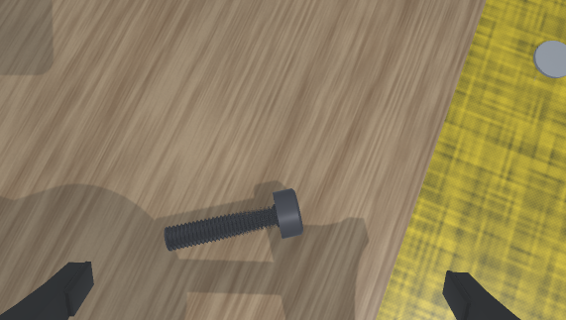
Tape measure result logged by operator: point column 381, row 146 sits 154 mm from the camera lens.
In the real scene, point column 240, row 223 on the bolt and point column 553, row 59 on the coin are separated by 128 mm, point to point.
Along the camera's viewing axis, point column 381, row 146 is 154 mm out.
